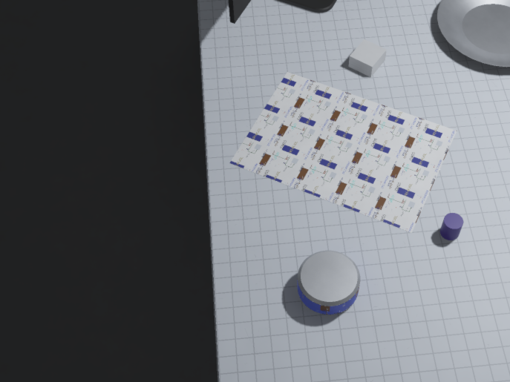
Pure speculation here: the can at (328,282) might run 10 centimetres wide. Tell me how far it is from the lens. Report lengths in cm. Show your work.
True size ≈ 8.3 cm
Opposite edges: (298, 282), (359, 282)
Size in the image = 359 - 298 = 61 px
Focal length ≈ 760 px
Distance = focal length * true size / size in the image = 760 * 8.3 / 61 = 103.4 cm
